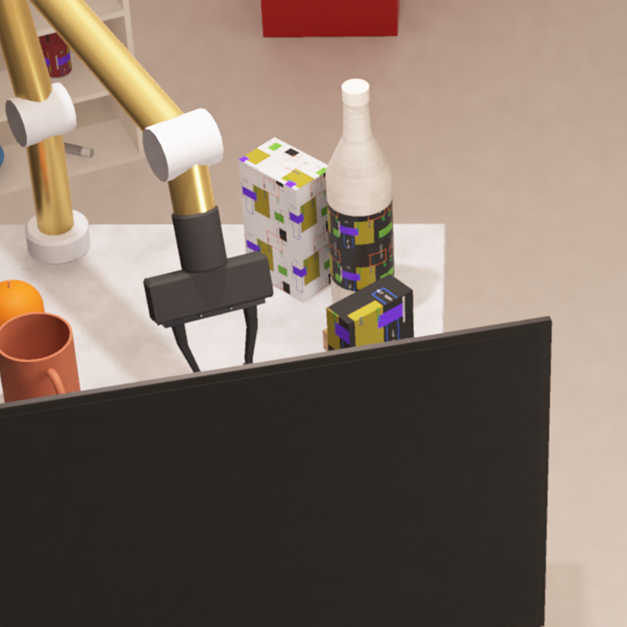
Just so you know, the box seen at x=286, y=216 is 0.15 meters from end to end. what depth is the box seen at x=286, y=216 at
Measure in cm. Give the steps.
Actual span = 15.0 cm (as stated)
Endpoints: (282, 141), (287, 293)
Span in pixels = √((287 - 282)² + (293 - 141)²) = 152 px
Focal length ≈ 2330 px
Depth = focal length · actual span / span in pixels = 2330 · 15.0 / 152 = 229.9 cm
